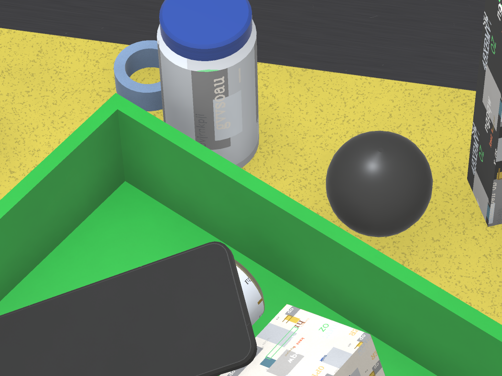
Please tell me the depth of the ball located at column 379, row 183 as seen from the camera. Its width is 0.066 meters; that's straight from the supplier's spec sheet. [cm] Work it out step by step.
Actual size: about 6.6 cm (given)
Opposite edges: (326, 178), (432, 189)
Size in the image = sqrt((432 - 326)^2 + (189 - 178)^2) = 107 px
Focal length: about 2040 px
Depth = focal length * actual size / size in the image = 2040 * 6.6 / 107 = 125.8 cm
